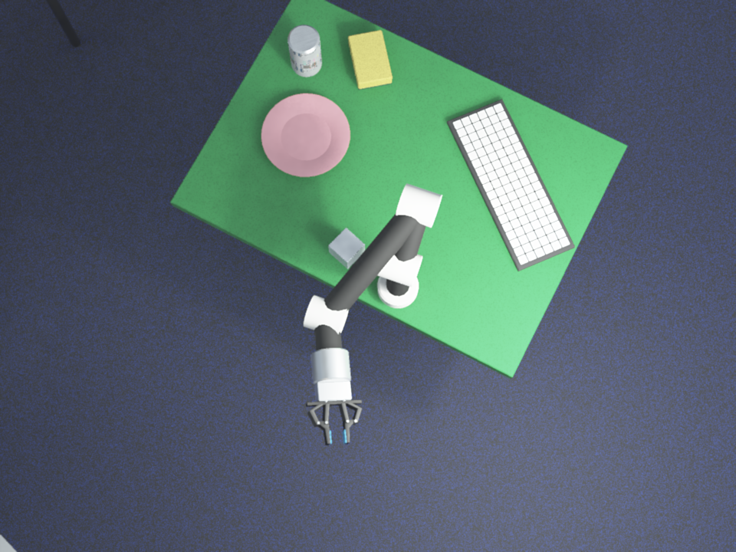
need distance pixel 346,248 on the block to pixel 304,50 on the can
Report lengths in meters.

The distance is about 0.42 m.

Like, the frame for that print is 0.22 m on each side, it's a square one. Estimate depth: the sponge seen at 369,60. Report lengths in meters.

The depth is 2.39 m.

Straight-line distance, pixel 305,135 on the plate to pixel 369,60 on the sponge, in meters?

I'd say 0.21 m.

